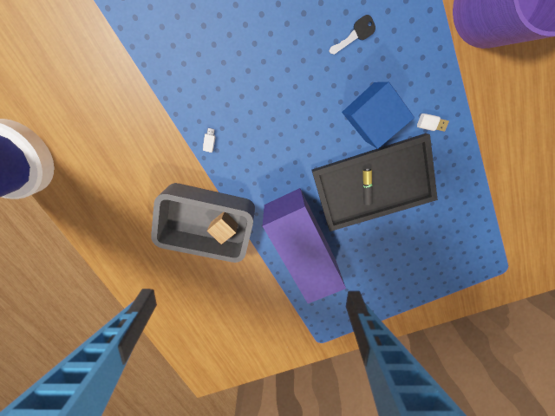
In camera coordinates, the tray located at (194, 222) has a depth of 37 cm.
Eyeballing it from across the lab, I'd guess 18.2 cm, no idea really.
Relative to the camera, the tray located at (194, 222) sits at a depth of 37 cm.
